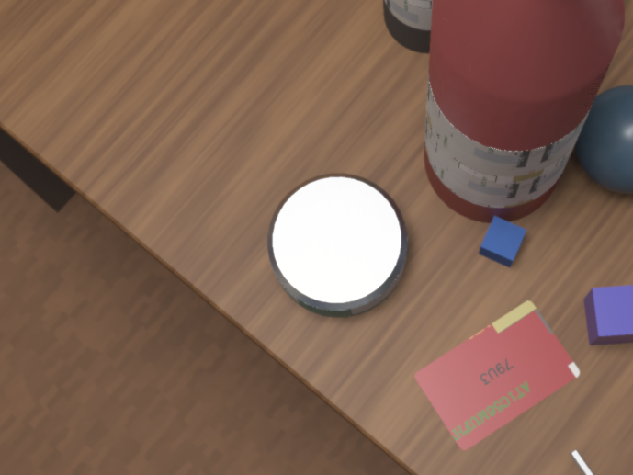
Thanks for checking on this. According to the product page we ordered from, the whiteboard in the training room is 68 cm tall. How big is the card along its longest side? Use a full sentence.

The span of the card along its longest direction is 8.5 cm.

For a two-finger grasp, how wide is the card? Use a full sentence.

The width of the card is 5.4 cm.

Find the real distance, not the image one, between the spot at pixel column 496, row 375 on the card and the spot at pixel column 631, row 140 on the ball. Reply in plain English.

Straight-line distance, the spot at pixel column 496, row 375 on the card to the spot at pixel column 631, row 140 on the ball: 16.3 cm.

